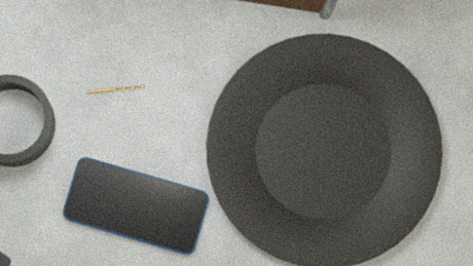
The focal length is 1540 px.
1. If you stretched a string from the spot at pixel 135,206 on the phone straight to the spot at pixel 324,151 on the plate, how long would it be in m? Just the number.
0.21
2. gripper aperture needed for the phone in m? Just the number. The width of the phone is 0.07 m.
0.07
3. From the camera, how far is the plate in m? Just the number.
1.67
